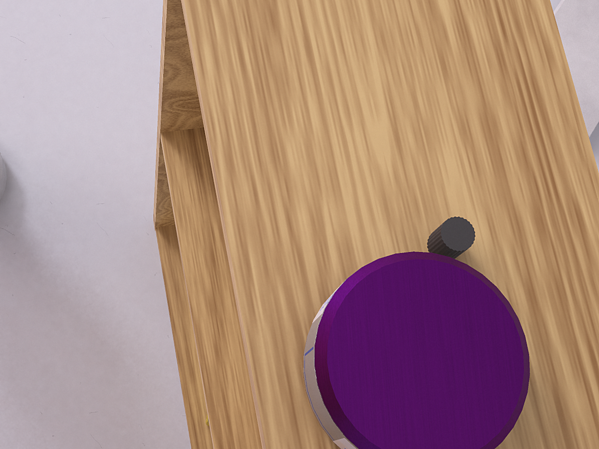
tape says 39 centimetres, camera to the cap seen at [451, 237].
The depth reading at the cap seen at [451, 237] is 39 centimetres.
